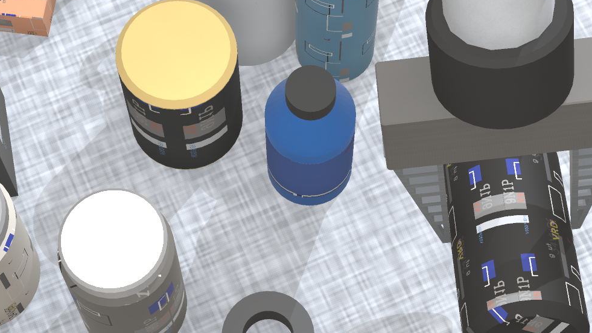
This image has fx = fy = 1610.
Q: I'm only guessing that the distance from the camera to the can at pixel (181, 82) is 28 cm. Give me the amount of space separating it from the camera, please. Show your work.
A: Physical size: about 7.2 cm
Edge pixels: (124, 98), (238, 69)
Size in the image = sqrt((238 - 124)^2 + (98 - 69)^2) = 118 px
Depth = focal length * physical size / size in the image = 1610 * 7.2 / 118 = 98.2 cm
